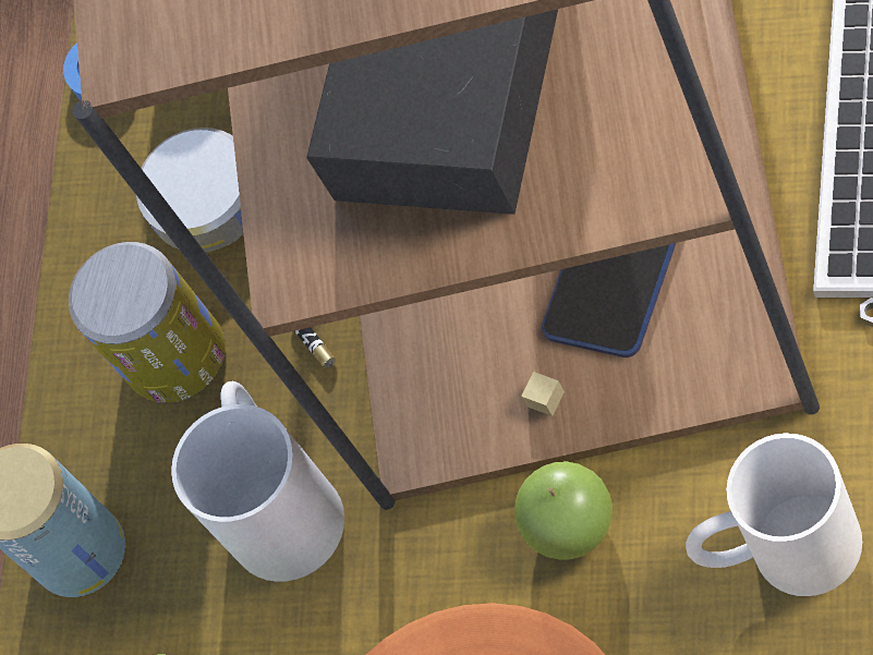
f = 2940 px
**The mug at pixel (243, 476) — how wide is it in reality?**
0.08 m

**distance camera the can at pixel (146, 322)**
The can at pixel (146, 322) sits about 1.92 m away.

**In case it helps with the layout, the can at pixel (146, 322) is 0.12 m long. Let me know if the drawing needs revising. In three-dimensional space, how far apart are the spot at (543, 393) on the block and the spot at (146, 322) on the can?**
I get 0.25 m.

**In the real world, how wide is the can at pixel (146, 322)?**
0.07 m

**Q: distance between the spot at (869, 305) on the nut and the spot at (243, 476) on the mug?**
I get 0.42 m.

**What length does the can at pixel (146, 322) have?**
It's 0.12 m long.

